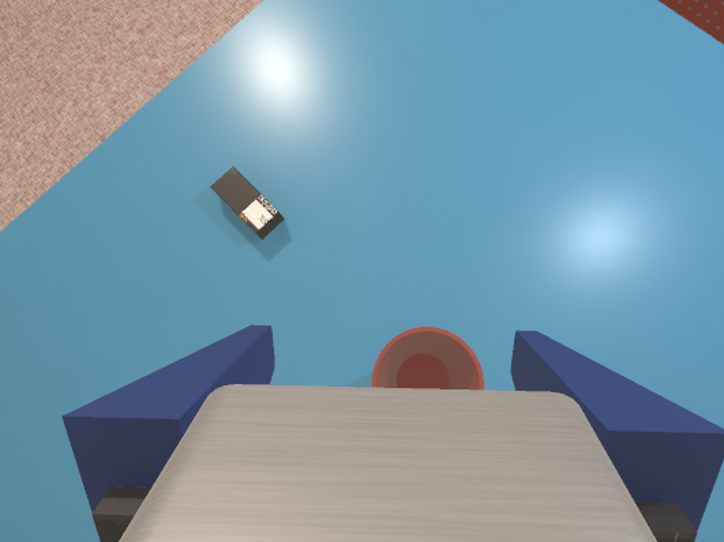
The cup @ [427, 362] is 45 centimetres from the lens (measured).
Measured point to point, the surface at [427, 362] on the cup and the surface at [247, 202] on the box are 24.8 centimetres apart.
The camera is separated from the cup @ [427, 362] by 45 centimetres.
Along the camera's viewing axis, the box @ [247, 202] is 48.4 centimetres out.
